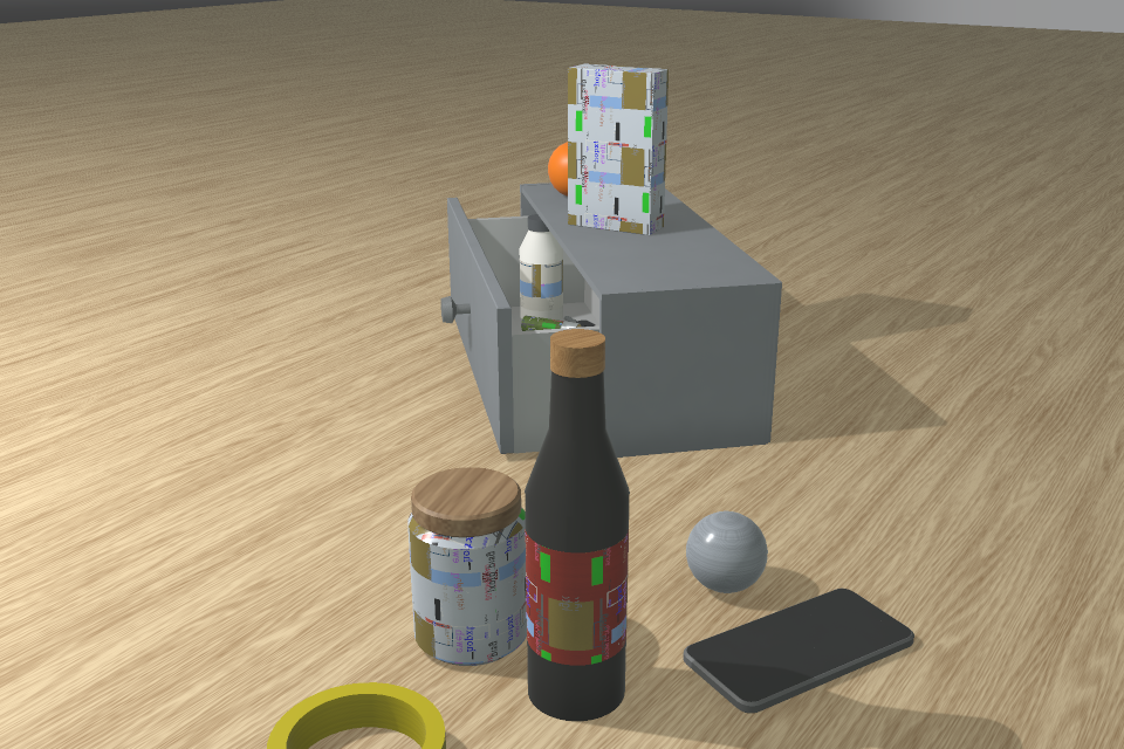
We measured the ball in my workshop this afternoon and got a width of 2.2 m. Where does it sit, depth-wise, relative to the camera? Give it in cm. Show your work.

2.2 m can't be right, so I'll go by the picture.
True size ≈ 5.5 cm
Opposite edges: (697, 523), (755, 581)
Size in the image = √((755 - 697)² + (581 - 523)²) = 82 px
Focal length ≈ 1150 px
Distance from the camera = focal length × true size / size in the image = 1150 × 5.5 / 82 = 77.1 cm
